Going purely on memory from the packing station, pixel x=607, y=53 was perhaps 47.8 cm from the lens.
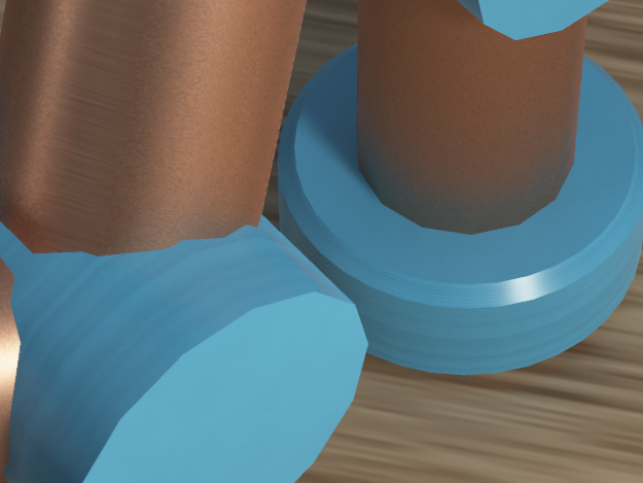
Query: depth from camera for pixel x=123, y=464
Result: 57.2 cm.
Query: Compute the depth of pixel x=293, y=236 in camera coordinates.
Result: 78.5 cm.
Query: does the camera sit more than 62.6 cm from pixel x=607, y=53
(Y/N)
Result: Y.
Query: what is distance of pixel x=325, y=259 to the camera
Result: 77.2 cm.
